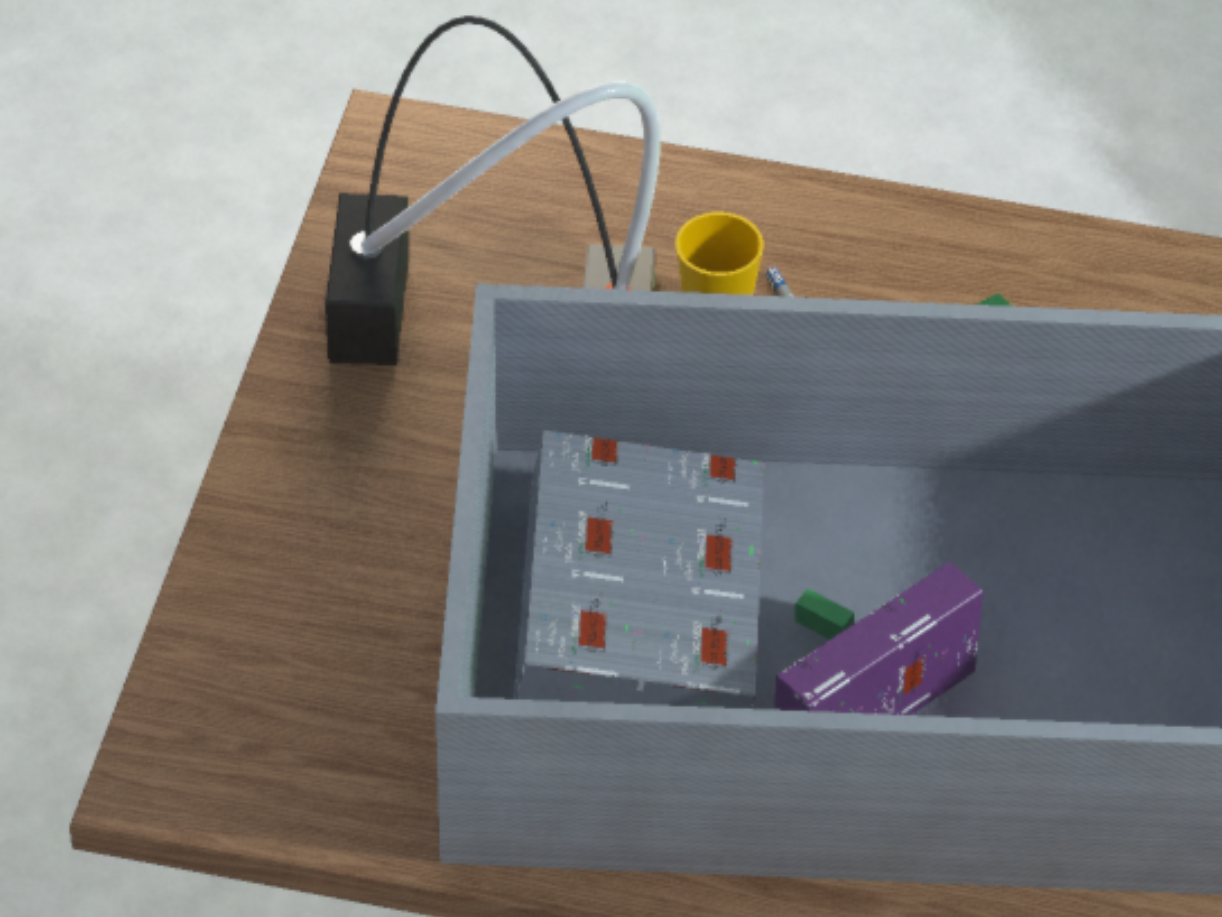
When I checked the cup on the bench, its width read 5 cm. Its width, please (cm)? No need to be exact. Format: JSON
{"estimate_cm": 5}
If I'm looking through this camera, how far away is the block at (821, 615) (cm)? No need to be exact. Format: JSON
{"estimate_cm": 281}
